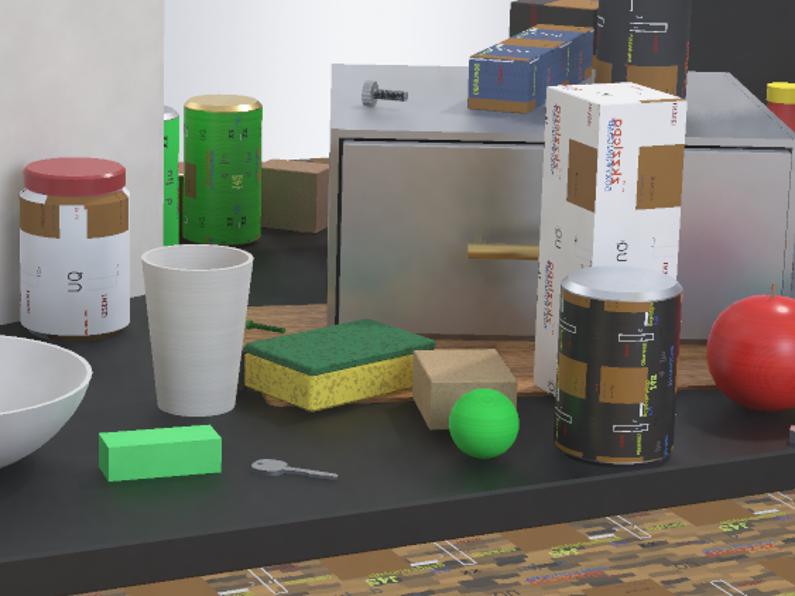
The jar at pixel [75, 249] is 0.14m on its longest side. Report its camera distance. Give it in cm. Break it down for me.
True span ≈ 14.0 cm, as given
Endpoints: (74, 157), (74, 341)
Span in pixels = 341 − 157 = 184 px
Focal length ≈ 2250 px
Distance from the camera = focal length × true span ÷ span in pixels = 2250 × 14.0 ÷ 184 = 171.2 cm
